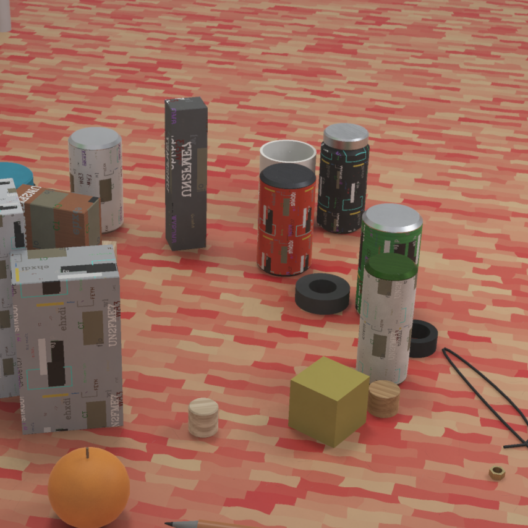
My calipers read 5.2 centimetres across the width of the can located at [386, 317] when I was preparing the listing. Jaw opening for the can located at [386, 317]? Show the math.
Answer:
Physical size = 5.2 cm (from the question)
No estimate is needed, so the answer is 5.2 cm.
